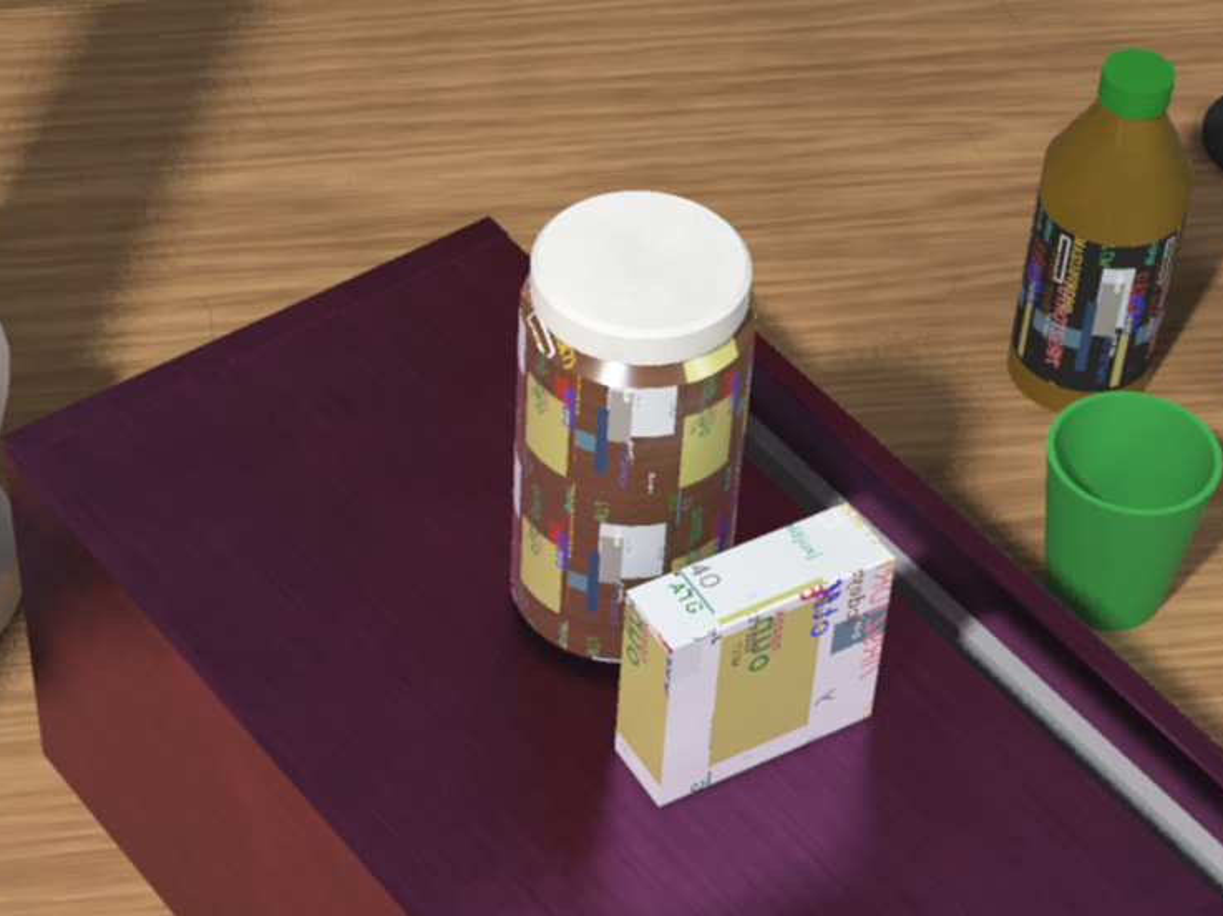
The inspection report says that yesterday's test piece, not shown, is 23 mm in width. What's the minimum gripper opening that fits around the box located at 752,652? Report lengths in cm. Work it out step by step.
Distance: about 104.1 cm
Edge pixels: (617, 709), (889, 593)
Size in the image = sqrt((889 - 617)^2 + (709 - 593)^2) = 296 px
Focal length: about 3240 px
Physical size = distance * size in the image / focal length = 104.1 * 296 / 3240 = 9.5 cm
